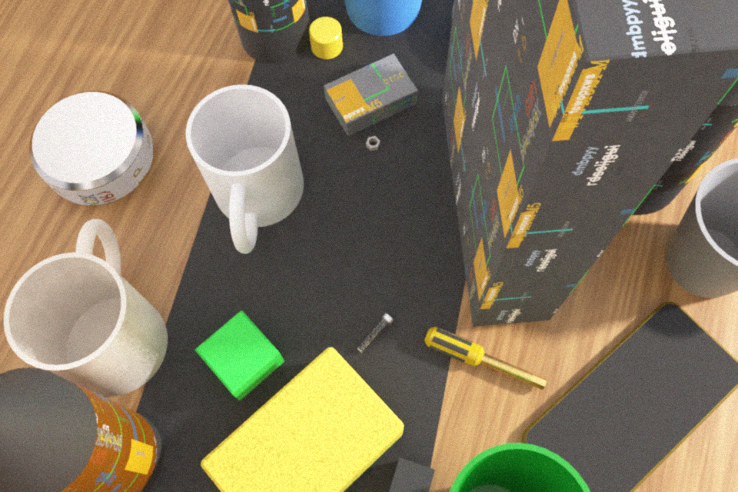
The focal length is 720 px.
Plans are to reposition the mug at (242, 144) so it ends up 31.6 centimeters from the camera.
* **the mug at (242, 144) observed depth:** 55.6 centimeters
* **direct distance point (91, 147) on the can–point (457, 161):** 26.9 centimeters
